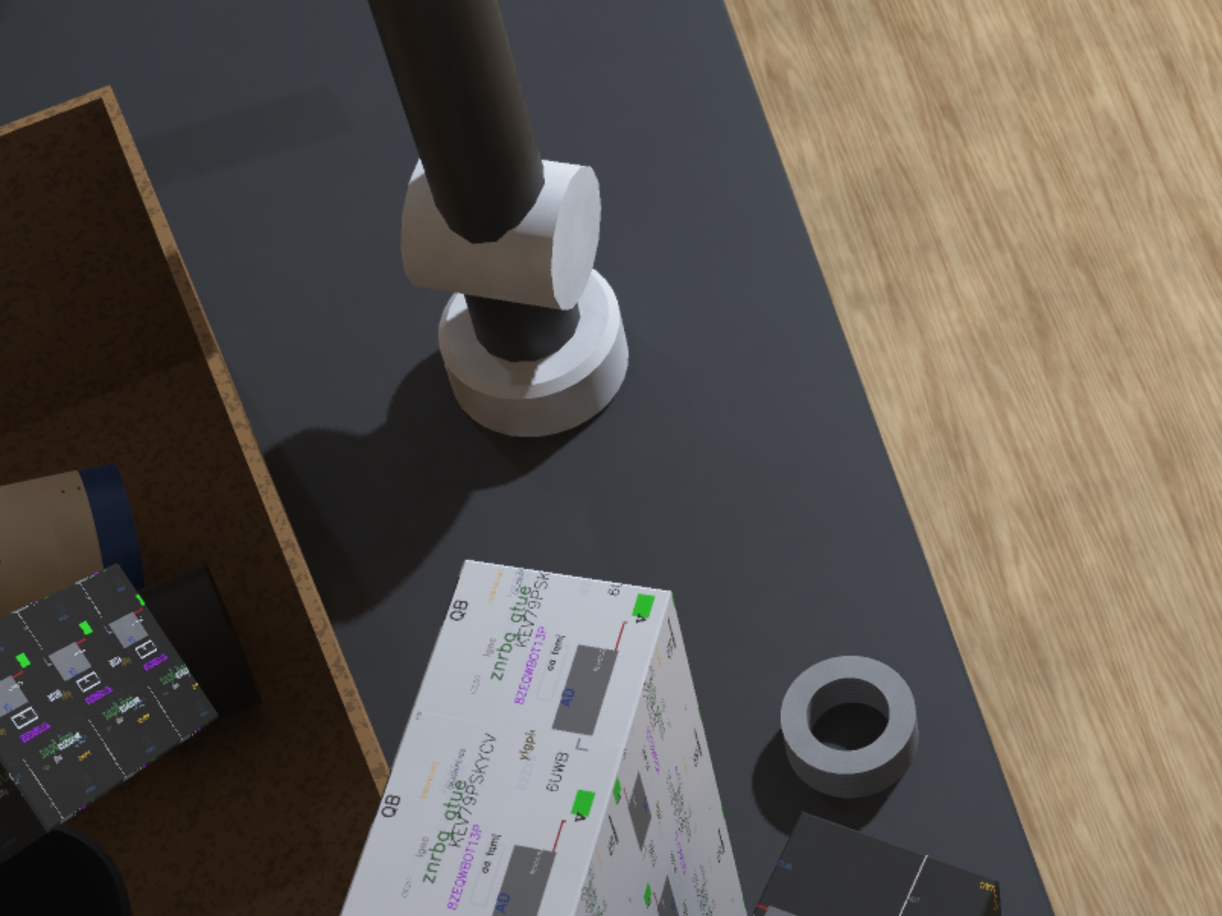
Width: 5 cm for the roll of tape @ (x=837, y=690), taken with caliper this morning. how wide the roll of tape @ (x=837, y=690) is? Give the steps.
Physical span = 5.0 cm (given)
So the width is 5.0 cm.
